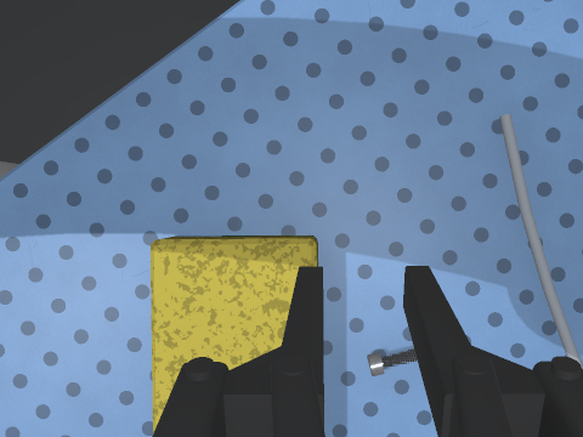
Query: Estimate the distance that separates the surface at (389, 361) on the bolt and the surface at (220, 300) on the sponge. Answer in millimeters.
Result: 77 millimeters.
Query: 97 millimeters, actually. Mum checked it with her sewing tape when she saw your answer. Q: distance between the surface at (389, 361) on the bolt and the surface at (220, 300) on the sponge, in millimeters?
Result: 97 millimeters.
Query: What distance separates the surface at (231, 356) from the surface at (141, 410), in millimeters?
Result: 77 millimeters.
